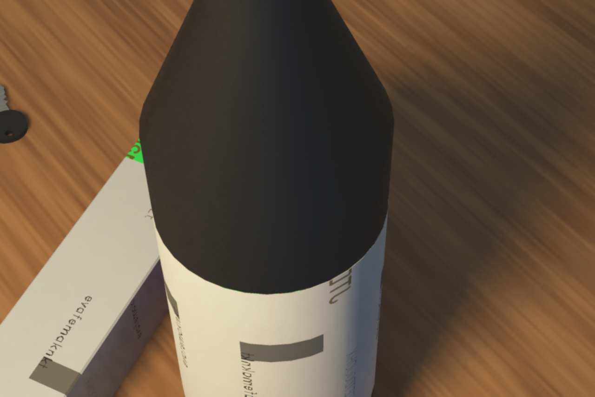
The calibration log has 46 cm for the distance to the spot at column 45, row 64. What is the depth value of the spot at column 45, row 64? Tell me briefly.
The stated value is 46 cm.
